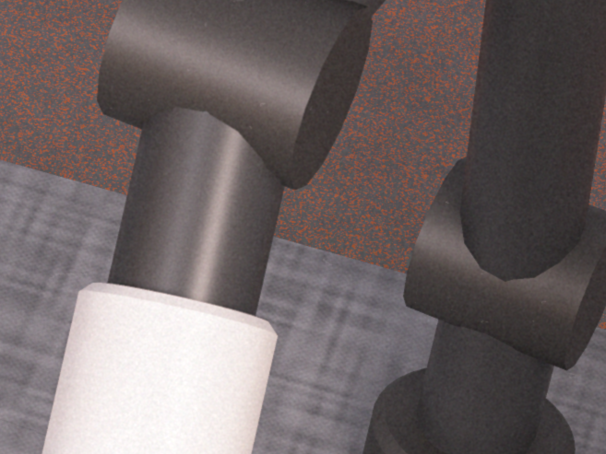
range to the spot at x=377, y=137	3.55 m
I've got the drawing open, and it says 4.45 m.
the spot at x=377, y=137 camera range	4.45 m
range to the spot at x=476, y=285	2.19 m
